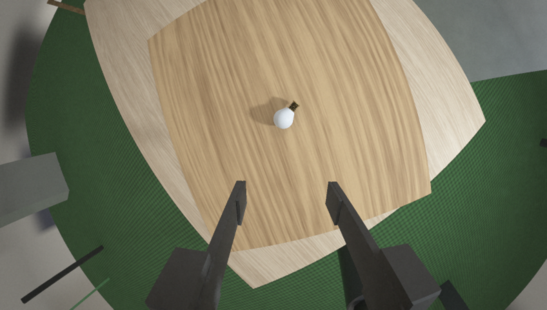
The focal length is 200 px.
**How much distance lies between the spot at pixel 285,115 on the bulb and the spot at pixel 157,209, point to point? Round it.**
About 1.35 metres.

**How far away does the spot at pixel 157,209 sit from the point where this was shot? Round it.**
About 1.2 metres.

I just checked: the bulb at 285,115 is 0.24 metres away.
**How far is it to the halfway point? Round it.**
0.12 metres.

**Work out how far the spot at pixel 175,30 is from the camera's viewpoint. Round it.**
About 0.27 metres.

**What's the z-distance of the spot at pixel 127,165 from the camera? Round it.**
About 1.21 metres.

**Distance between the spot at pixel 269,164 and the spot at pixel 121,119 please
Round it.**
About 1.45 metres.

